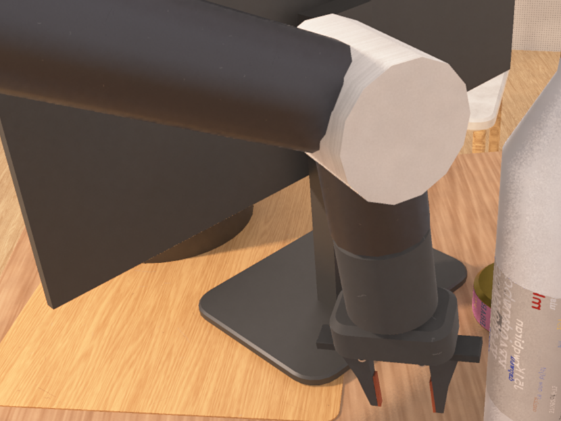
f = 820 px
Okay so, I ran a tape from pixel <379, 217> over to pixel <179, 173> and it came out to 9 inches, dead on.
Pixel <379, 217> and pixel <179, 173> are 9 inches apart.
